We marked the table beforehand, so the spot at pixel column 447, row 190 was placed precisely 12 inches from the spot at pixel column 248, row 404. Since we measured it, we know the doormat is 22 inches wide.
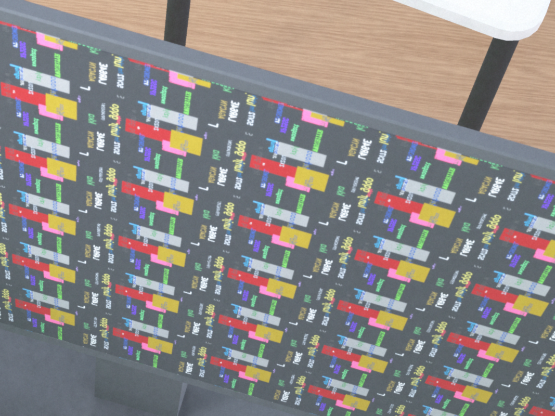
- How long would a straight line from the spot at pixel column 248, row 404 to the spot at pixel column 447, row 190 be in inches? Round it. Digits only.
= 12
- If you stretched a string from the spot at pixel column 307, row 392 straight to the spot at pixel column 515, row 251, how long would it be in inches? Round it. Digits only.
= 7
